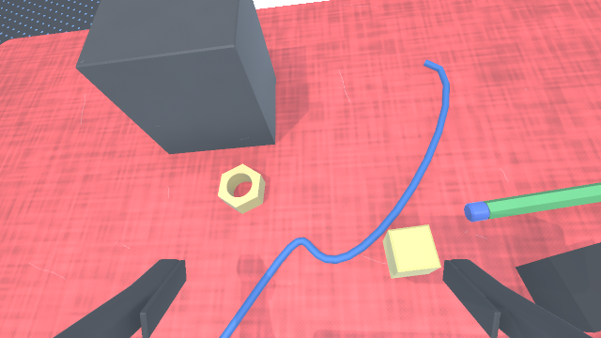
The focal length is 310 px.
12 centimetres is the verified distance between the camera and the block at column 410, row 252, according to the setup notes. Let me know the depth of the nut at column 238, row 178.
16.4 centimetres
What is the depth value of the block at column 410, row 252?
12 centimetres
